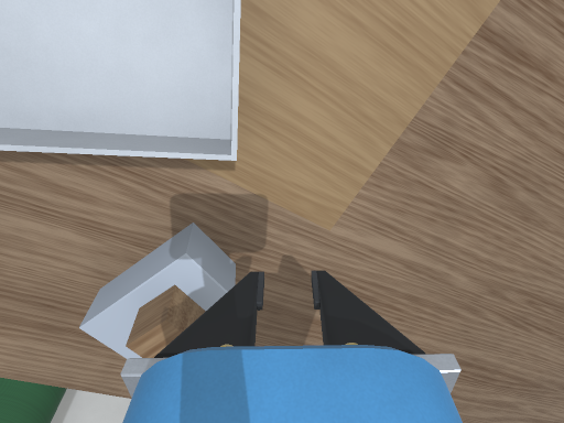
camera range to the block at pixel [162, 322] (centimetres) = 16.1
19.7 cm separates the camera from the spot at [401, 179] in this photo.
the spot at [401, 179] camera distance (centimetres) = 19.7
